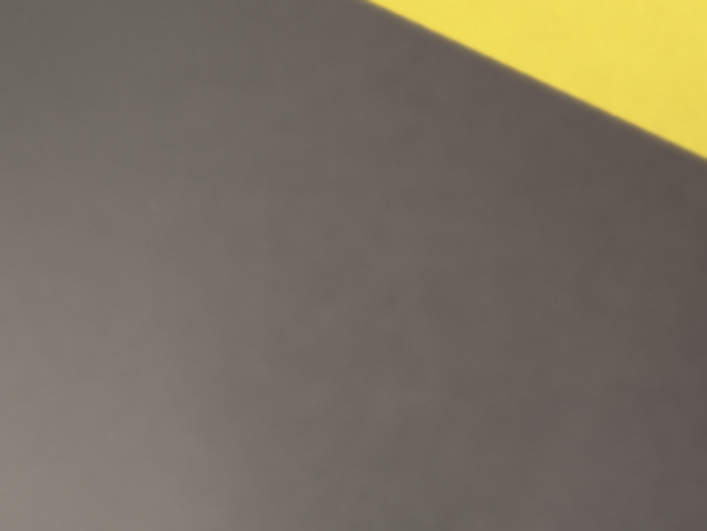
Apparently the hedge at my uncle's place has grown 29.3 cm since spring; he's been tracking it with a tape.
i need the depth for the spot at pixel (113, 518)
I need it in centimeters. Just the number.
119.1
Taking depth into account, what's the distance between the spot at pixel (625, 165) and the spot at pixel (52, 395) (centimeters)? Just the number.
56.3
